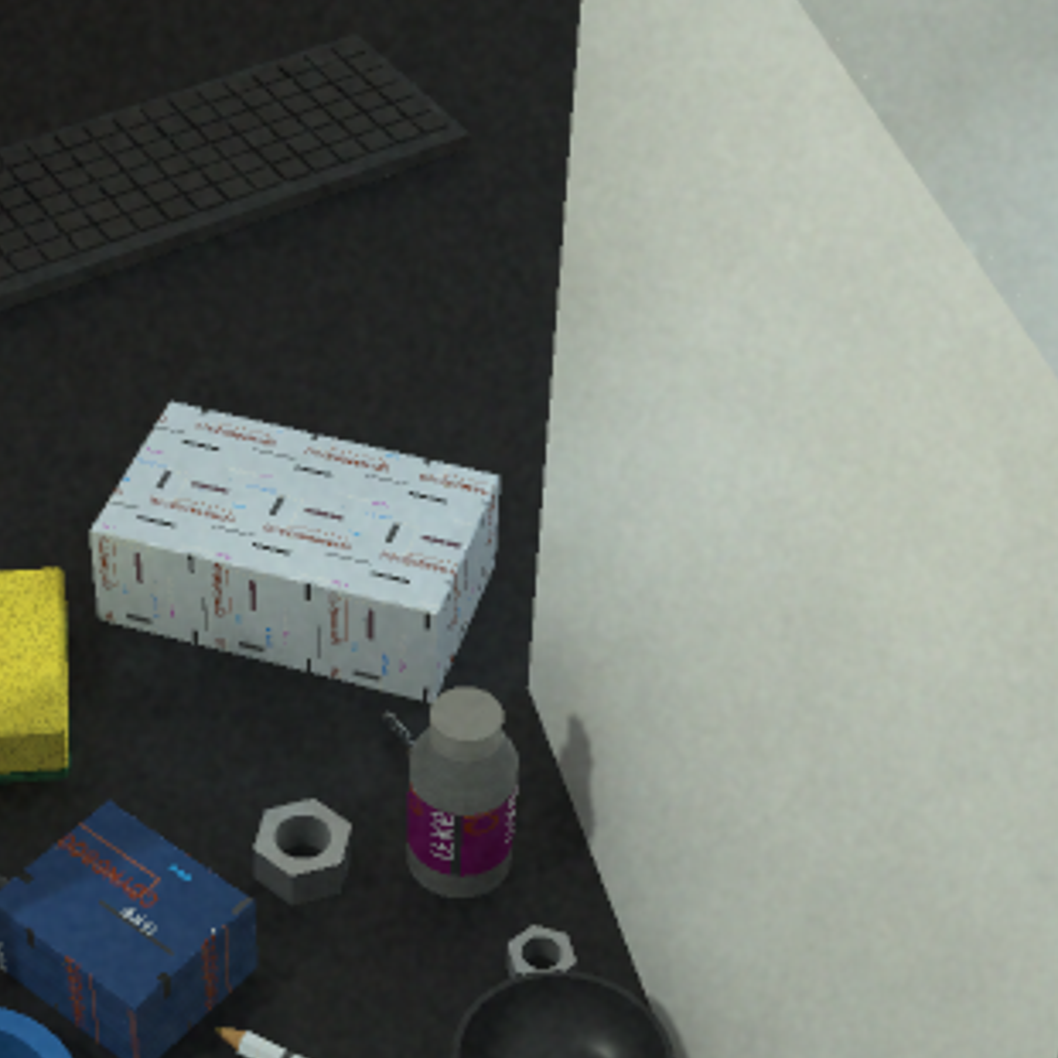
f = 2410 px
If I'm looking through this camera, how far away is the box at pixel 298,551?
roughly 1109 mm
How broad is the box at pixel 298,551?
roughly 114 mm
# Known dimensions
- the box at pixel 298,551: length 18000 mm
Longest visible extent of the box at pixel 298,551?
About 178 mm, going by the photo. Is 18000 mm a typo?
